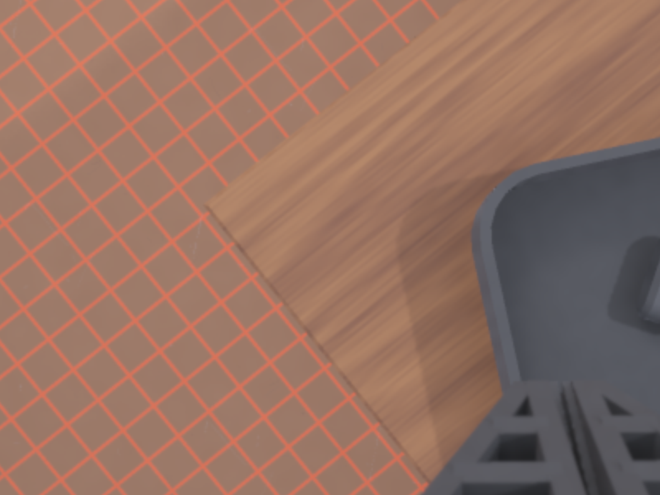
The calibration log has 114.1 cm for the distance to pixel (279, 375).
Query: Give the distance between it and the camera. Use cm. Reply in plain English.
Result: According to the information above, 114.1 cm.
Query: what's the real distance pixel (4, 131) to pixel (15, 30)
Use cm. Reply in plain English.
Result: 13.5 cm
